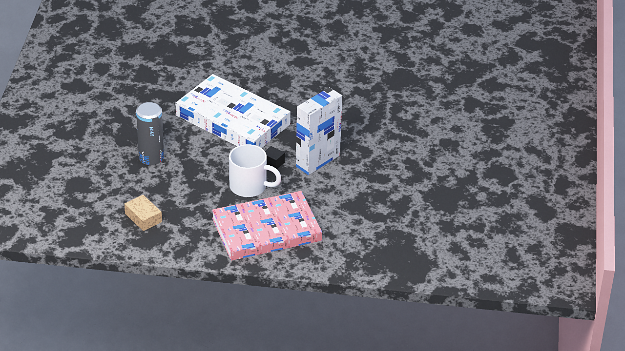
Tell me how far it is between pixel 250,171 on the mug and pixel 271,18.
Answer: 0.63 m
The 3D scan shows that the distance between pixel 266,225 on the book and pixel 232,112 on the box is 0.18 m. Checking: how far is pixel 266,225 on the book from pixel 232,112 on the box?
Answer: 0.18 m
